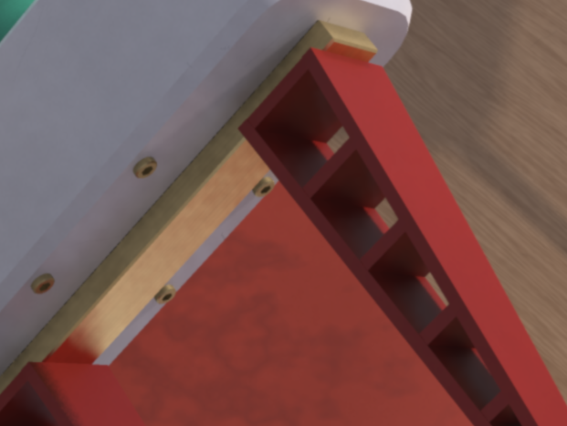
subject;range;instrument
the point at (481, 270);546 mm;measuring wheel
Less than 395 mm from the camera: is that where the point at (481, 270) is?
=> no
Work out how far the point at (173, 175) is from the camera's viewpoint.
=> 577 mm
